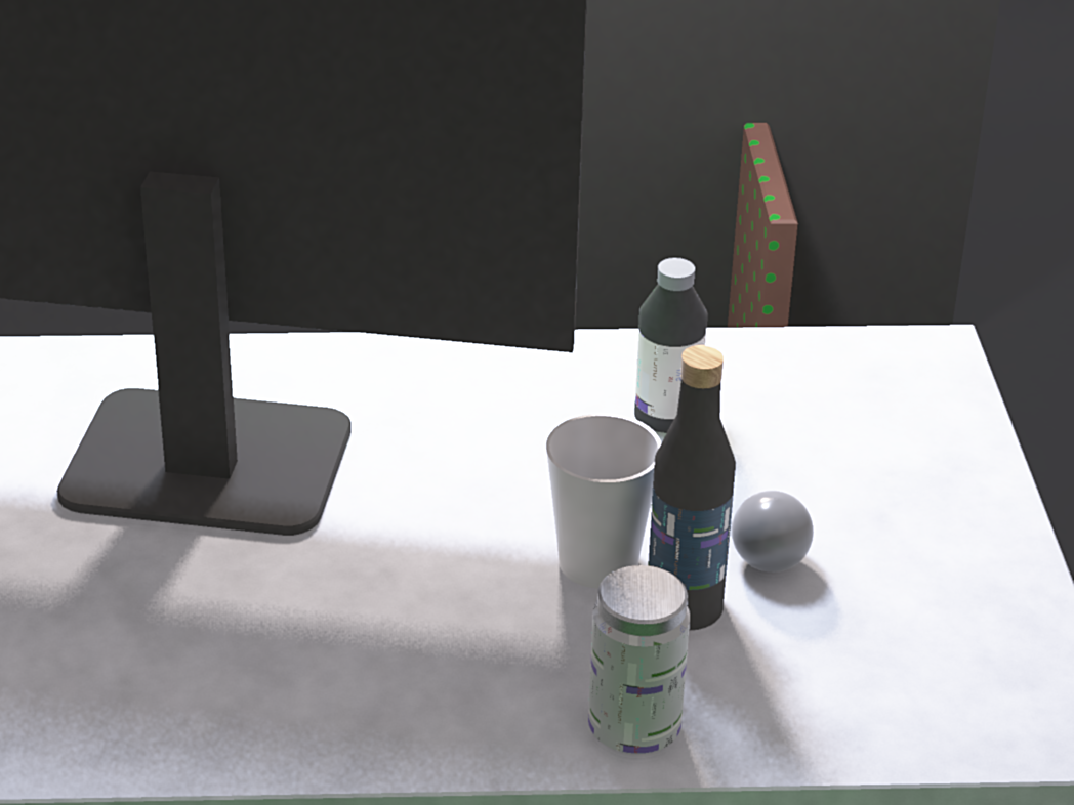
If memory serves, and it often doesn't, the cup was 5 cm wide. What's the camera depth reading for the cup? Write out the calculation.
True size ≈ 7.5 cm
Endpoints: (551, 492), (649, 508)
Size in pixels = √((649 - 551)² + (508 - 492)²) = 99 px
Focal length ≈ 2280 px
Distance from the camera = focal length · true size / size in pixels = 2280 · 7.5 / 99 = 172.7 cm
